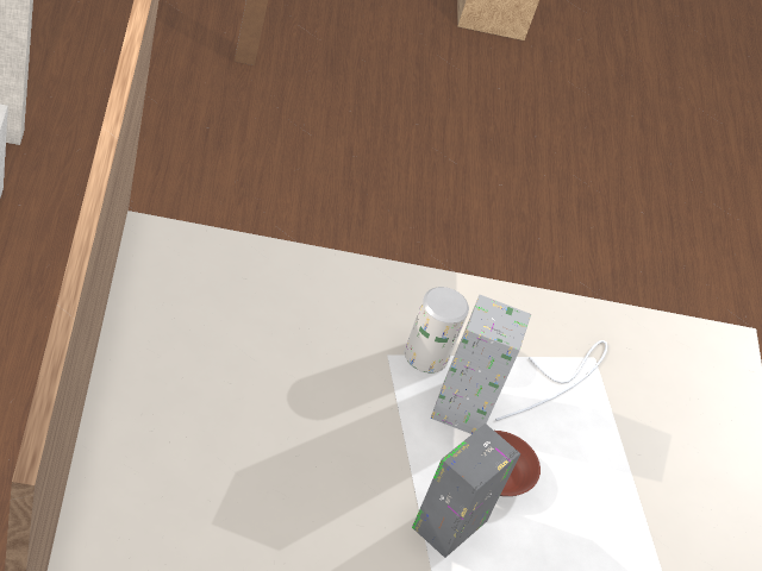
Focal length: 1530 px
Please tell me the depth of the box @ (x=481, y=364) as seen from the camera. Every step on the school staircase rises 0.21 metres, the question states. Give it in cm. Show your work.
Physical size ≈ 7.5 cm
Edges: (455, 355), (507, 377)
Size in pixels = √((507 - 455)² + (377 - 355)²) = 56 px
Depth = focal length × physical size / size in pixels = 1530 × 7.5 / 56 = 204.9 cm
